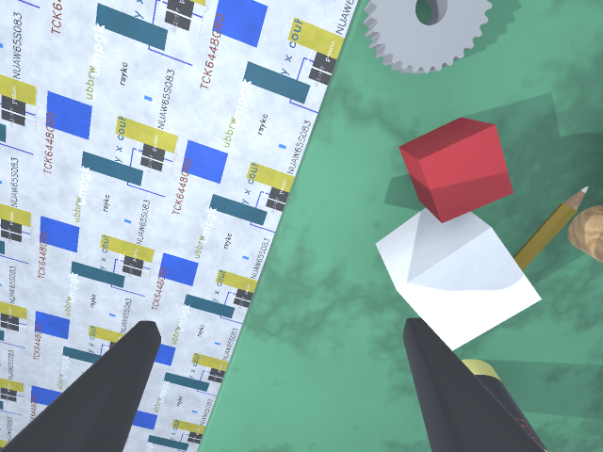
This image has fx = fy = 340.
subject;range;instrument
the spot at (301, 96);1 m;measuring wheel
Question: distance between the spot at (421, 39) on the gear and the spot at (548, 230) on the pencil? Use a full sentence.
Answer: The 3D distance between the spot at (421, 39) on the gear and the spot at (548, 230) on the pencil comes to 0.158 m.

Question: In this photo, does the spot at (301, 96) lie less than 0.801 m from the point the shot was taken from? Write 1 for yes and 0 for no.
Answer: 0

